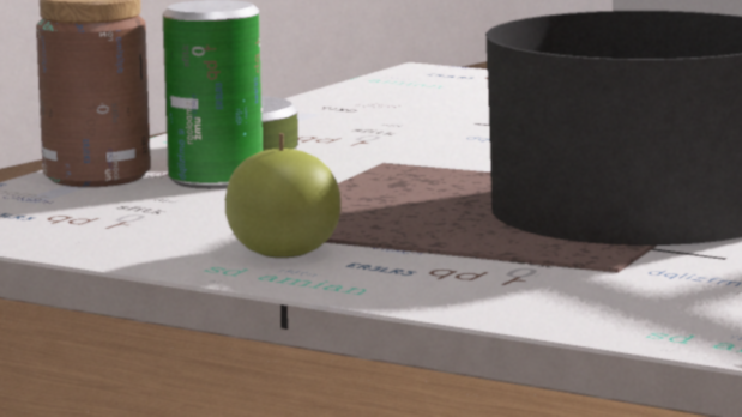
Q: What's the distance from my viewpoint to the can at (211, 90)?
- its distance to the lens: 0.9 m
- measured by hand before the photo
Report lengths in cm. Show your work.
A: Distance from the camera: about 90.0 cm (as stated)
No estimate is needed, so the answer is 90.0 cm.
